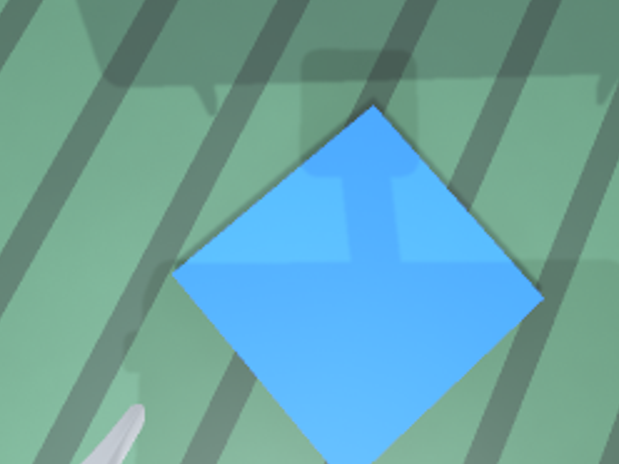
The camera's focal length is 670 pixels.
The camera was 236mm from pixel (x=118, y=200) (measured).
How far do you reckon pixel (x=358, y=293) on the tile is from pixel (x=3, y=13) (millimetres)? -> 157
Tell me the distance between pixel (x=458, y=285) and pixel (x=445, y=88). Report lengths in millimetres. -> 70
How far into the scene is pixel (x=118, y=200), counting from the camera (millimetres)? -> 236
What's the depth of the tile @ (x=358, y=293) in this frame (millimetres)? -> 227
